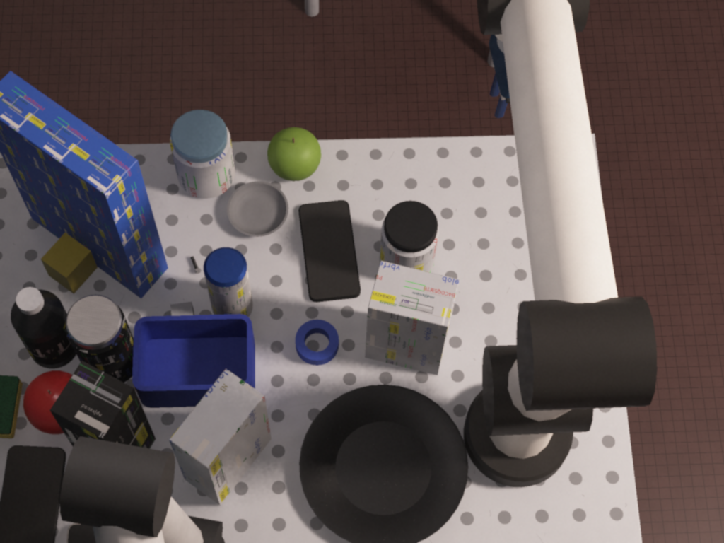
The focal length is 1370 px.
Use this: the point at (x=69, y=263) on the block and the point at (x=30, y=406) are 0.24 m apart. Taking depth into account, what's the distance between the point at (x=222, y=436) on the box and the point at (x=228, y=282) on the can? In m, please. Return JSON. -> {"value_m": 0.26}
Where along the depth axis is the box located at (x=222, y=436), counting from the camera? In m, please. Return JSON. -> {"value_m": 1.88}
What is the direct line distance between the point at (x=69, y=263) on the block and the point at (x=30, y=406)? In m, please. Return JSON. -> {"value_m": 0.24}
